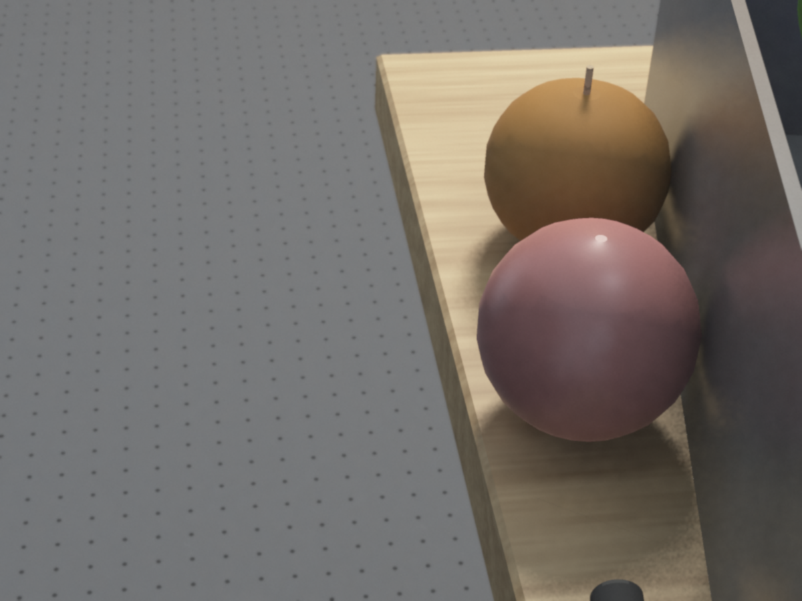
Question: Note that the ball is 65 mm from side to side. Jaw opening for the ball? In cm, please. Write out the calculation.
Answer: True size = 6.5 cm (your figure)
So the width is 6.5 cm.
